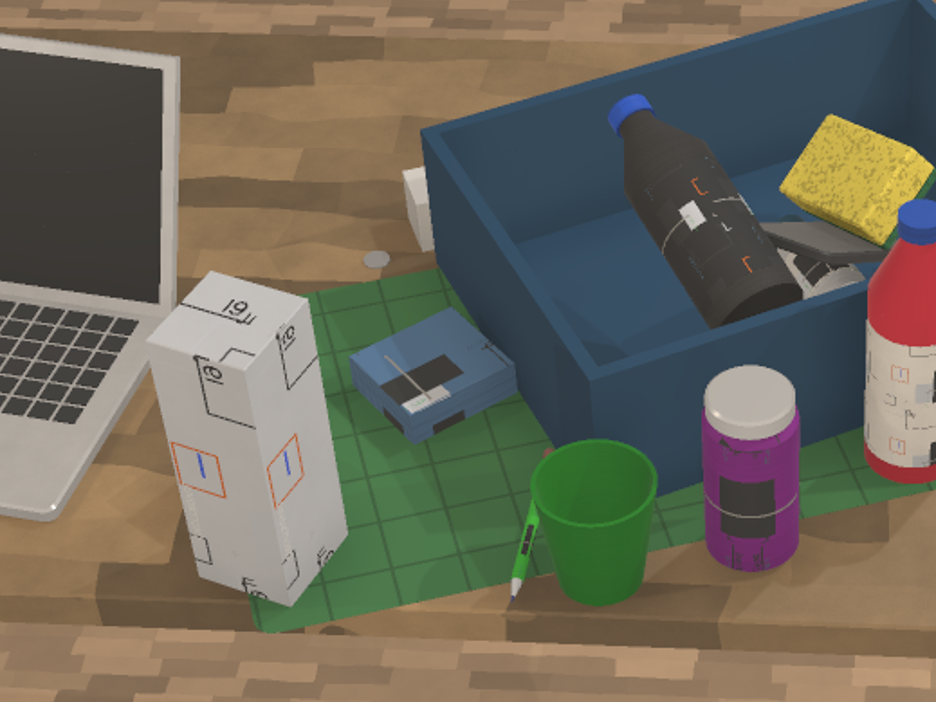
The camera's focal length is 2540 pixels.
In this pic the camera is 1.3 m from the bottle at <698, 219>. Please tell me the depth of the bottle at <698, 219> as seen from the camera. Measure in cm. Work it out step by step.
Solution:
Distance ~ 130.0 cm (as stated)
Answer: 130.0 cm
